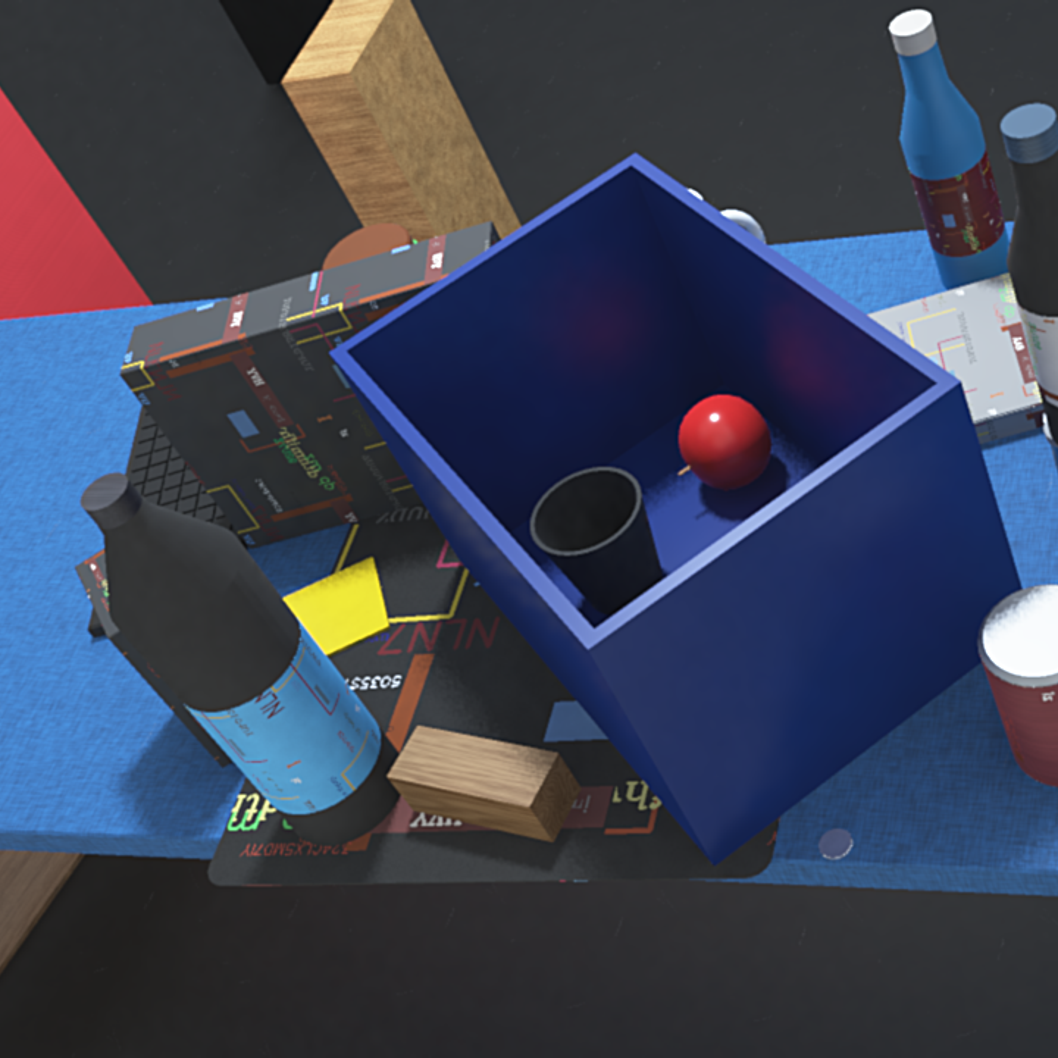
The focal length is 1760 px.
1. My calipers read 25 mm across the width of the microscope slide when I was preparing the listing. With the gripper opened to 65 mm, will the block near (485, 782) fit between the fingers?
Yes.
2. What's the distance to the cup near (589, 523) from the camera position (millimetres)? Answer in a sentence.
The cup near (589, 523) sits 1280 mm from the camera.
